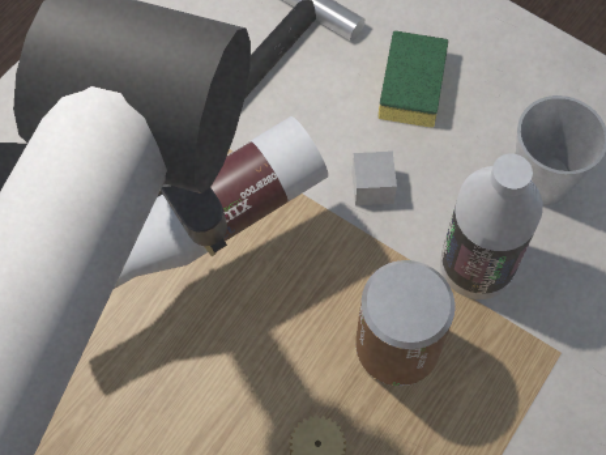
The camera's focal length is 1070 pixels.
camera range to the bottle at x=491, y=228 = 84 cm
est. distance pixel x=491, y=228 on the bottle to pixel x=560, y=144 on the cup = 20 cm
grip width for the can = 7 cm
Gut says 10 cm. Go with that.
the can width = 7 cm
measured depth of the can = 83 cm
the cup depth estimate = 100 cm
